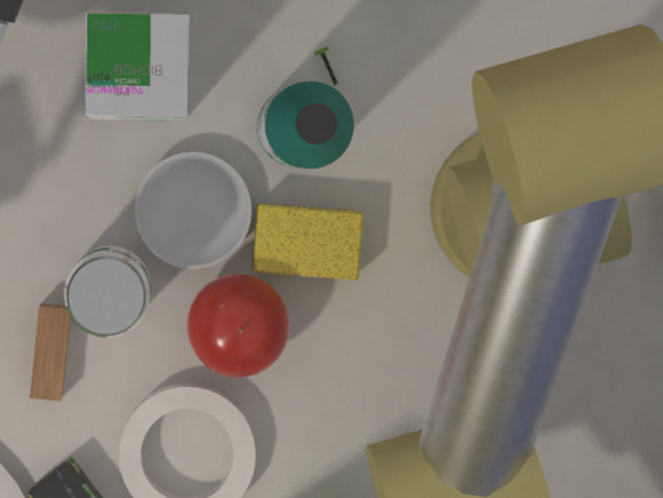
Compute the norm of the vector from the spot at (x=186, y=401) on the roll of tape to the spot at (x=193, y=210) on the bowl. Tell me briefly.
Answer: Around 0.5 ft, point to point.
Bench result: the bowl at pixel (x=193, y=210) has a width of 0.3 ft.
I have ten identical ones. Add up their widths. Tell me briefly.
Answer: Going by the figure you gave, it's 3 ft.
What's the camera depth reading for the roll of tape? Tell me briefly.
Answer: That's 4.7 ft.
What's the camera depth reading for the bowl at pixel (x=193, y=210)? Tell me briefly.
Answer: It's 4.8 ft away.
